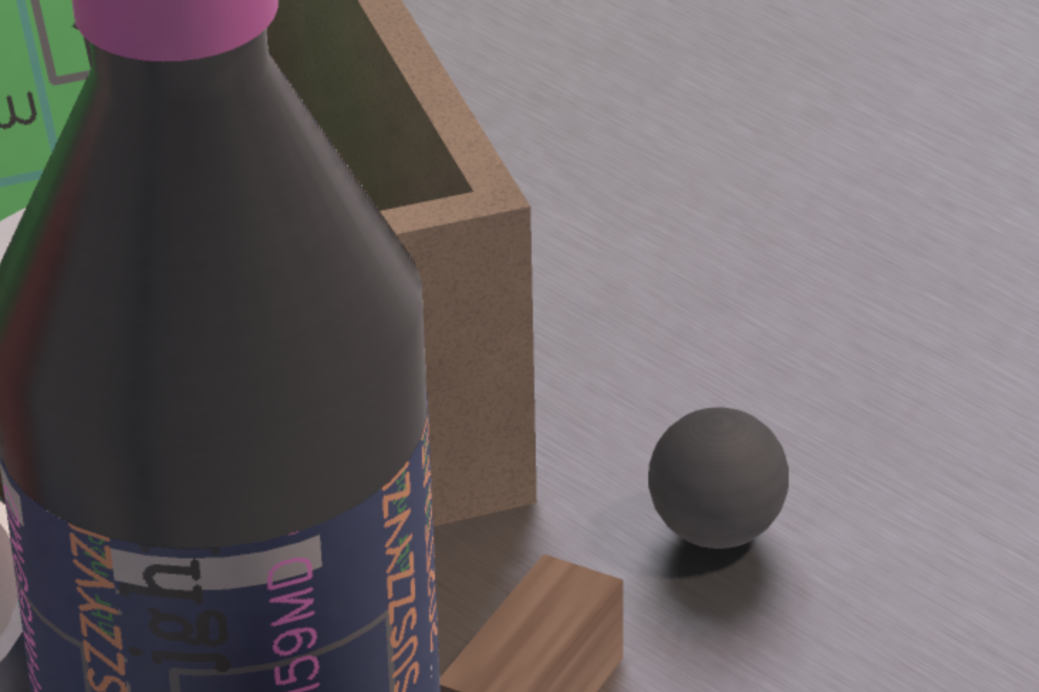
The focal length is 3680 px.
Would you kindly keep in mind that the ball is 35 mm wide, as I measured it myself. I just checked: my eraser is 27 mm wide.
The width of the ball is 35 mm.
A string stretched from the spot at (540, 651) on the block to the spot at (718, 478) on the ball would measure 75 mm.
